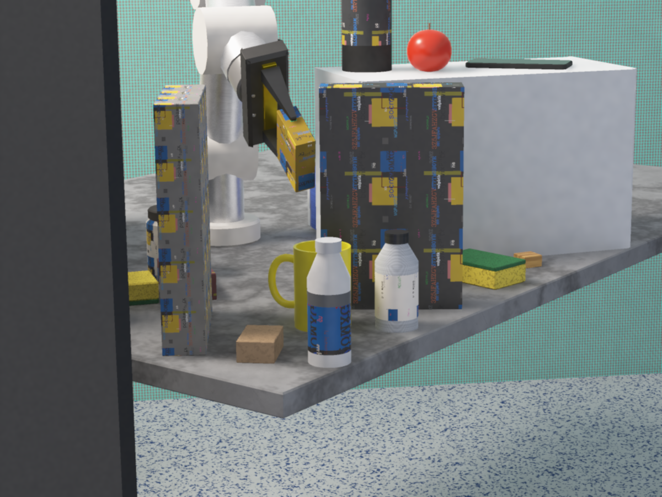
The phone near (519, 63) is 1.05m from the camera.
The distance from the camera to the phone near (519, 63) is 1.05m.
